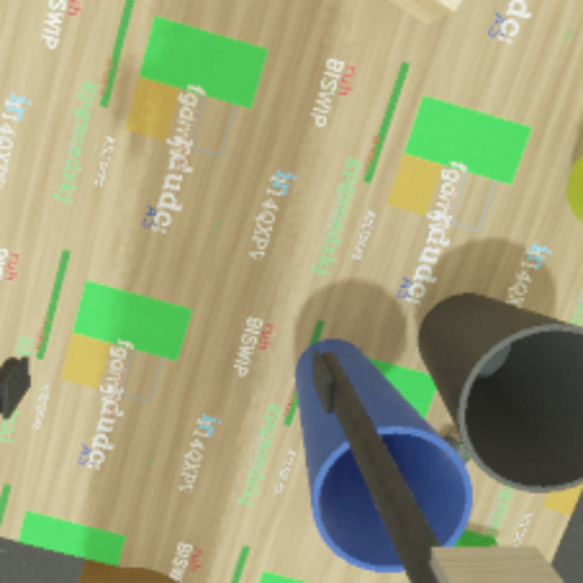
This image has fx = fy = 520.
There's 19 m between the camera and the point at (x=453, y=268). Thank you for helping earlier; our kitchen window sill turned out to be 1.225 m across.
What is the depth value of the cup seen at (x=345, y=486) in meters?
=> 0.296 m
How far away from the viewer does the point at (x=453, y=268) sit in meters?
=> Roughly 0.343 m. The 19 m figure must have the wrong number or unit.
